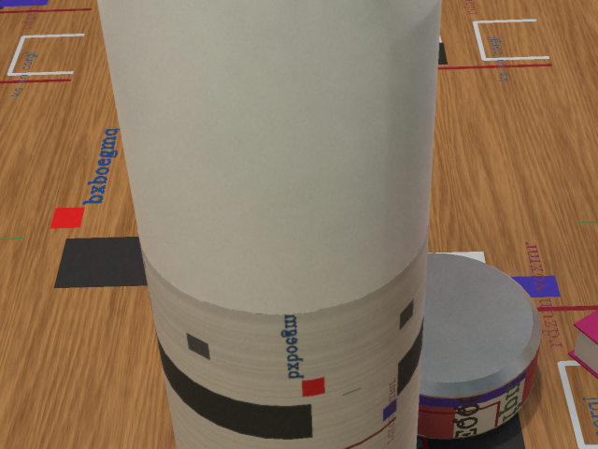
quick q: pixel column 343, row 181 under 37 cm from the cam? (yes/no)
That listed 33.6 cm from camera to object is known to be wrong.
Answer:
yes
